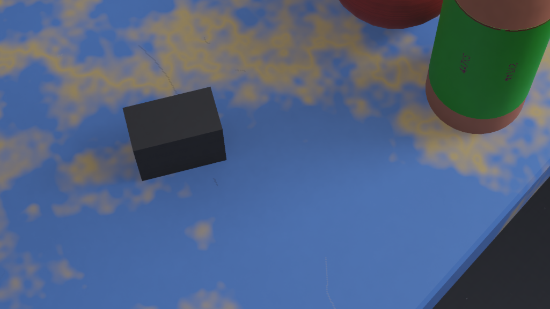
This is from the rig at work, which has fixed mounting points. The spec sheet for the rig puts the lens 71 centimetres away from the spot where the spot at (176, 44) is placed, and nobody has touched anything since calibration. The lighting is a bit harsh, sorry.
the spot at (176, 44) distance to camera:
71 centimetres
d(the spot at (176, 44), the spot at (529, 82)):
22 centimetres
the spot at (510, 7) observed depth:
55 centimetres
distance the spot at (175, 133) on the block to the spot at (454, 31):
17 centimetres
